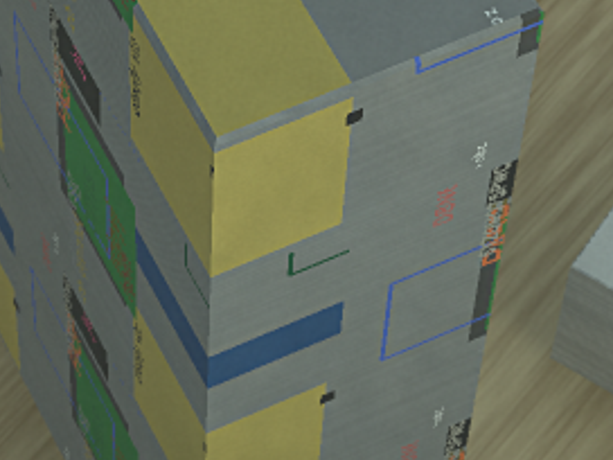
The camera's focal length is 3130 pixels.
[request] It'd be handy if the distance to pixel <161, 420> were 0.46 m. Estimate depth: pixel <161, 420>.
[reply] About 0.539 m
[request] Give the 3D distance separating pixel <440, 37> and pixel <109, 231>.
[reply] About 0.093 m
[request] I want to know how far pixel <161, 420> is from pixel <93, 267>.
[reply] About 0.029 m
